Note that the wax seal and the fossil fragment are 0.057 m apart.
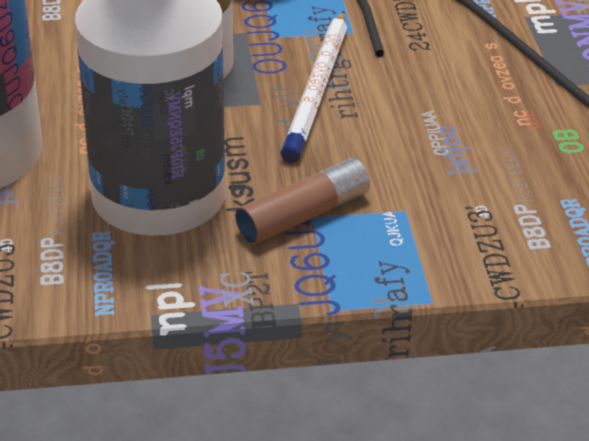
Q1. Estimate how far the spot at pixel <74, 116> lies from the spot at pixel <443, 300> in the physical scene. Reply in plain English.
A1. About 0.223 m.

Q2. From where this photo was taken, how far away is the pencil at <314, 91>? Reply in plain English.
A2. That's 0.749 m.

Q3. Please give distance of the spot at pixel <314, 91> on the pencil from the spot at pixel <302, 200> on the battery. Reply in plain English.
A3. About 0.098 m.

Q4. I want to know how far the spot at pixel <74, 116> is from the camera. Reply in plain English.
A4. Maybe 0.746 m.

